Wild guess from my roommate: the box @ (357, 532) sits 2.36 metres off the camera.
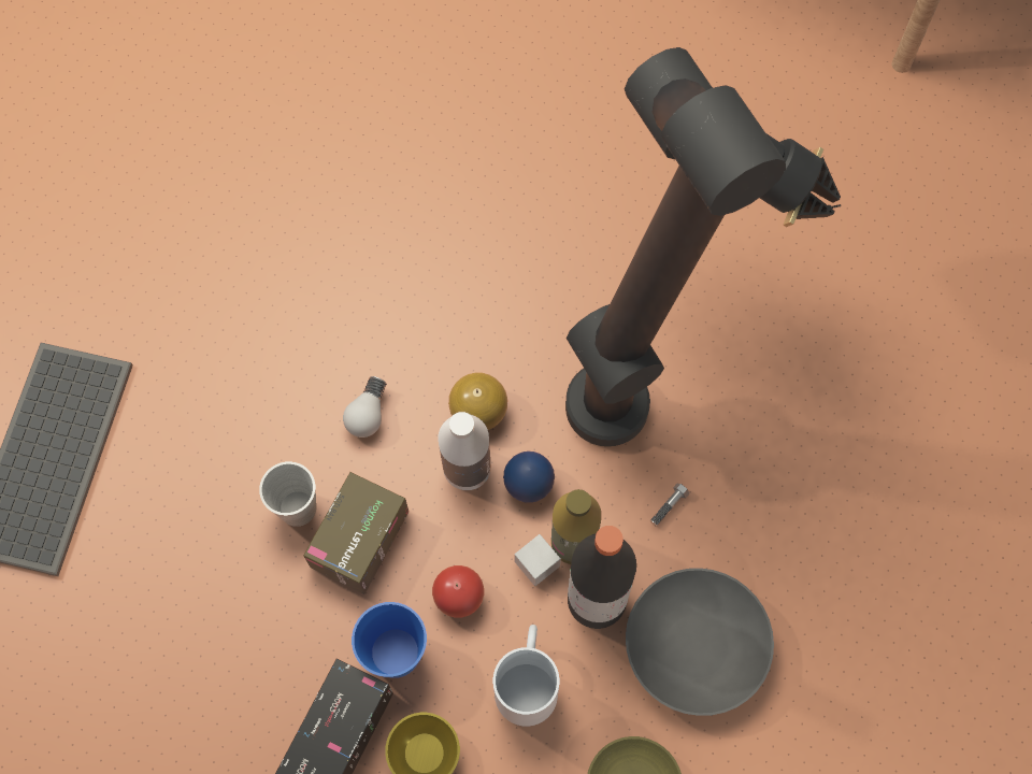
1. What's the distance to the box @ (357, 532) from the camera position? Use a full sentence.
The scene depth at the box @ (357, 532) is 1.86 metres.
